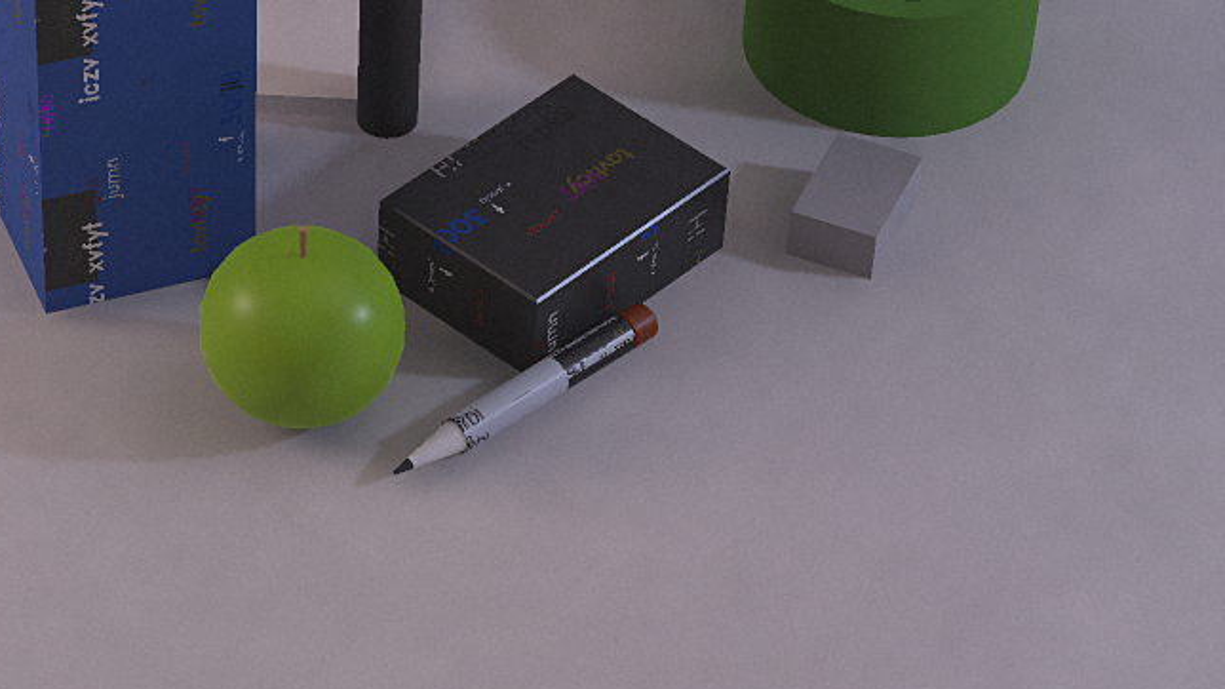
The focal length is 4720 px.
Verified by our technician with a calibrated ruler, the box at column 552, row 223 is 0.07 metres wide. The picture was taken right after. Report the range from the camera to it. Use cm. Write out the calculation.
Physical size = 7.0 cm (your figure)
Edges: (424, 308), (680, 140)
Size in the image = sqrt((680 - 424)^2 + (308 - 140)^2) = 306 px
Depth = focal length * physical size / size in the image = 4720 * 7.0 / 306 = 108.0 cm
